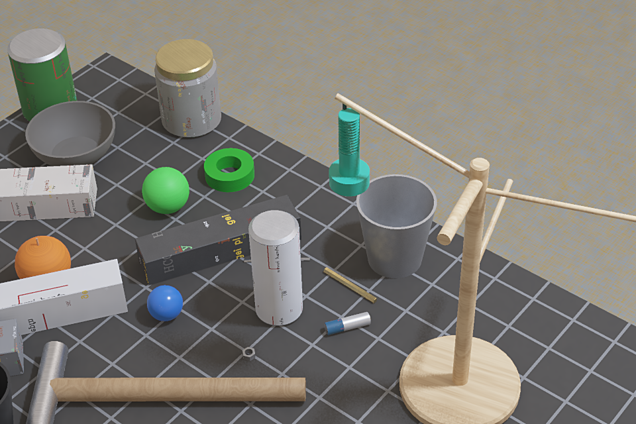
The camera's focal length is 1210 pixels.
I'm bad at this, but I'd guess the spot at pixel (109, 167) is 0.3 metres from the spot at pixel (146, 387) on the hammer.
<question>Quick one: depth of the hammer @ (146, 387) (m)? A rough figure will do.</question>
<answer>1.3</answer>
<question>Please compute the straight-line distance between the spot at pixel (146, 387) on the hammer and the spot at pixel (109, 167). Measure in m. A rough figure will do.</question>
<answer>0.4</answer>
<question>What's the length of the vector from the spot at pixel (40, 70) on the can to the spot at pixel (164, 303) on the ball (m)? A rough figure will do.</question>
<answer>0.4</answer>
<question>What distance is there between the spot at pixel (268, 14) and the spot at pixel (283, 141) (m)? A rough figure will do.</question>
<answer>0.5</answer>
